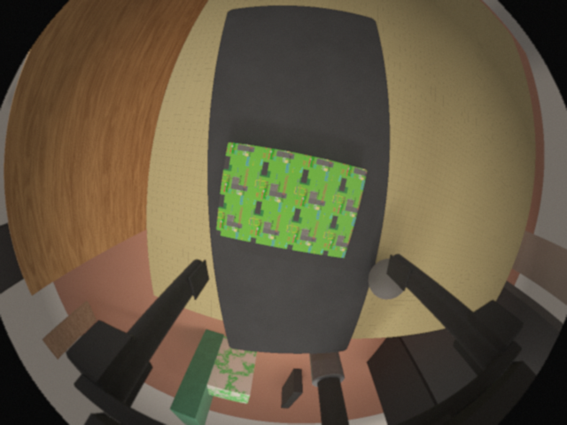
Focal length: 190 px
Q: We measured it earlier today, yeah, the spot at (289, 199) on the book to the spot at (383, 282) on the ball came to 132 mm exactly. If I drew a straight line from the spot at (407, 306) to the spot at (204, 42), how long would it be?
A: ~477 mm
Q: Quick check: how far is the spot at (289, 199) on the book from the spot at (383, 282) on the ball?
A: 132 mm
